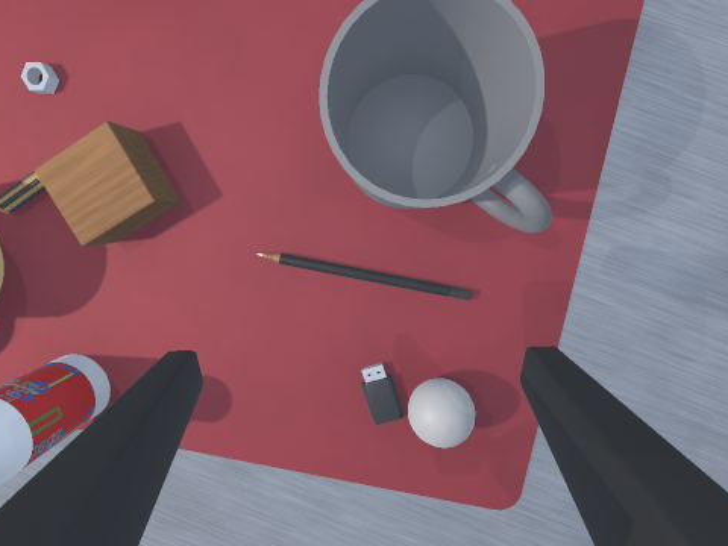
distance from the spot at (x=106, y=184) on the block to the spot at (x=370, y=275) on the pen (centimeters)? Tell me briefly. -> Straight line: 16.1 centimeters.
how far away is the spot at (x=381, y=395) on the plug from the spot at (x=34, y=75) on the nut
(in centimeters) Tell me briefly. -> About 29.7 centimeters, straight-line.
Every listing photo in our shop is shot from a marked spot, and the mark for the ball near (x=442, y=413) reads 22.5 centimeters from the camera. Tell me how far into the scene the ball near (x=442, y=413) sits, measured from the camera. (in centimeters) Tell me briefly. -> Based on your figure, 22.5 centimeters.
